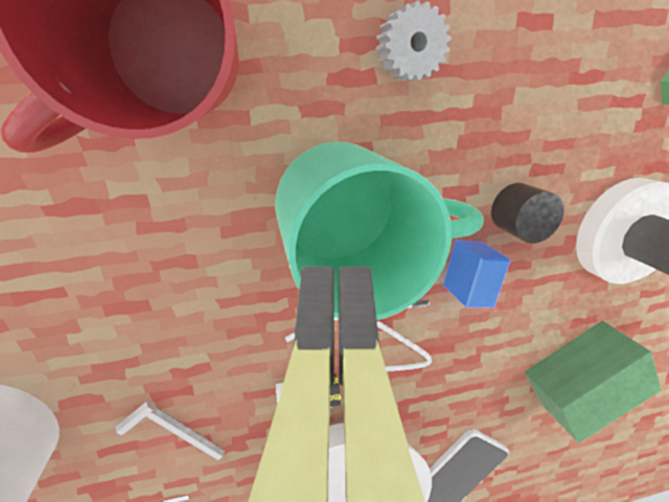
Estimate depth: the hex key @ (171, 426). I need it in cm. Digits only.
29.8

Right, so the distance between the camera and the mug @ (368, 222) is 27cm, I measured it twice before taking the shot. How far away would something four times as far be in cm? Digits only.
108

